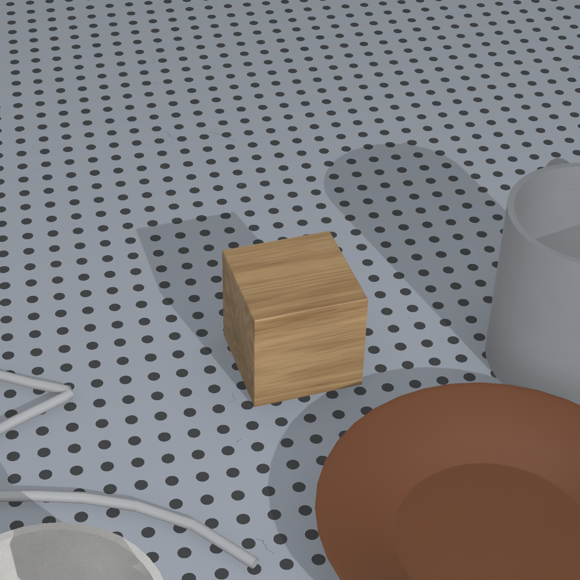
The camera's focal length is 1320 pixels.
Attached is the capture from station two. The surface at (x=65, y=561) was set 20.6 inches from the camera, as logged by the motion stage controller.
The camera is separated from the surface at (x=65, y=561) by 20.6 inches.
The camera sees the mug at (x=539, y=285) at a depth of 26 inches.
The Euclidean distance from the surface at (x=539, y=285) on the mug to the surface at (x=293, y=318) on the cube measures 4.9 inches.
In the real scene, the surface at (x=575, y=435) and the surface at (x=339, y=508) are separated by 5.2 inches, point to point.
